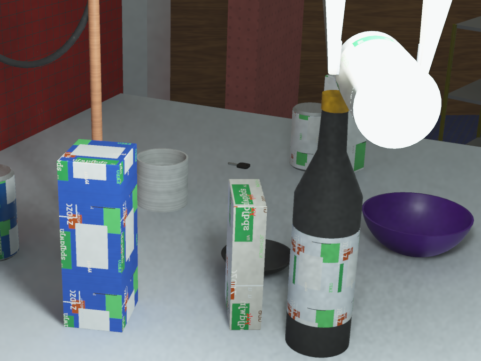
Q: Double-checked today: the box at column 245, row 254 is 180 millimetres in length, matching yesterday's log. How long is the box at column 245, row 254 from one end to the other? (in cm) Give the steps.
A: Actual size = 18.0 cm (as stated)
So the length is 18.0 cm.
